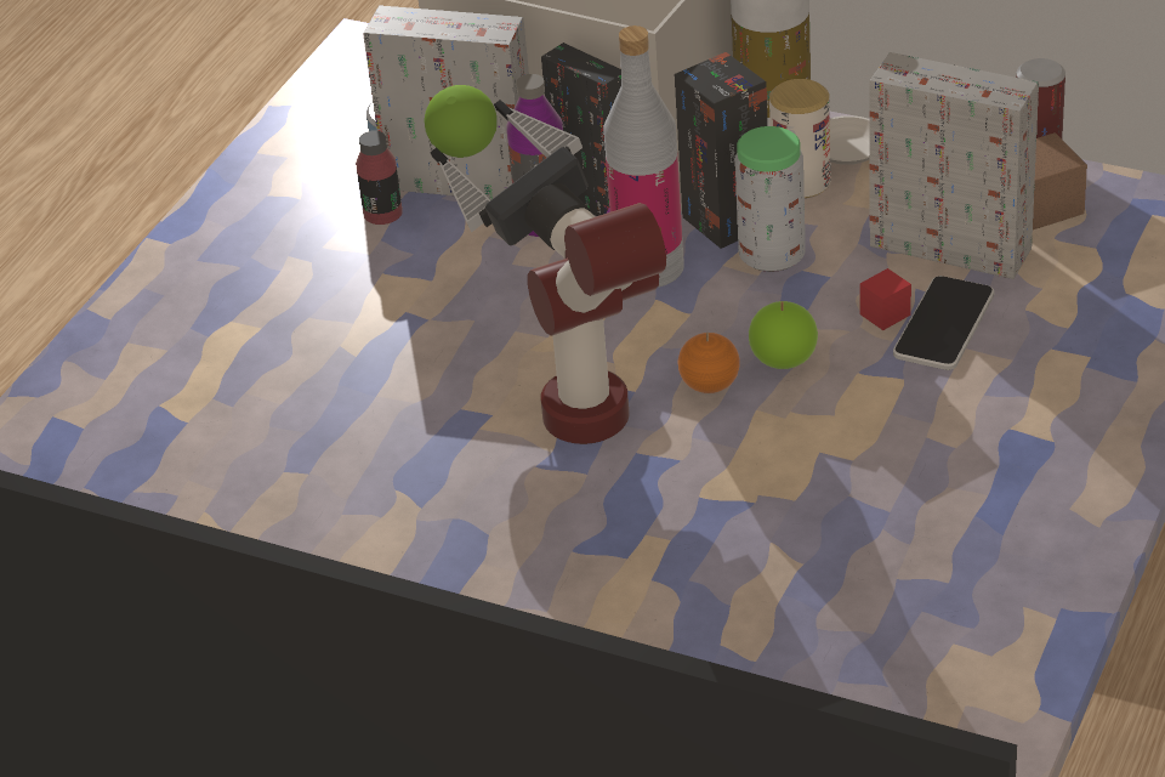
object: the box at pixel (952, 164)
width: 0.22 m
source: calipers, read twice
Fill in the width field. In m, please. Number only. 0.22
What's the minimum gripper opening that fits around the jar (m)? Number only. 0.09
